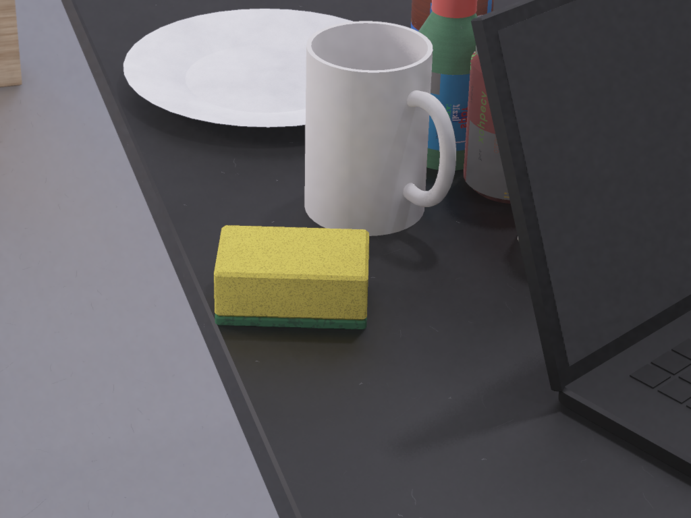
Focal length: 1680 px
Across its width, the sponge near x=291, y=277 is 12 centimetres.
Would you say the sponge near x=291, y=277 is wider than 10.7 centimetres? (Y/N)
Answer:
Y.
